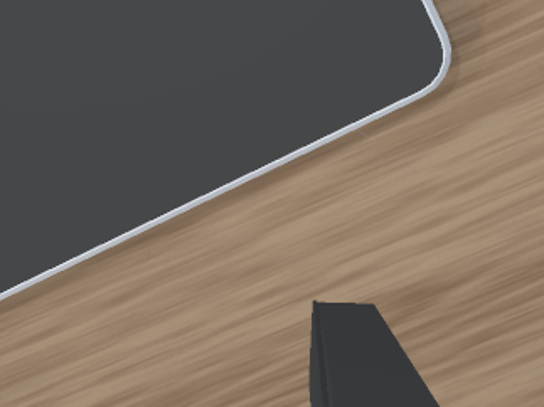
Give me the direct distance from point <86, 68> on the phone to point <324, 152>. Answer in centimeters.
5.7 cm
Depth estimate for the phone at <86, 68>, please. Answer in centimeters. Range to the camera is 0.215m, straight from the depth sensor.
21.5 cm
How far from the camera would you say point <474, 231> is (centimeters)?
23.7 cm
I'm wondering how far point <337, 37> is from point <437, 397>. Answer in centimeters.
8.7 cm
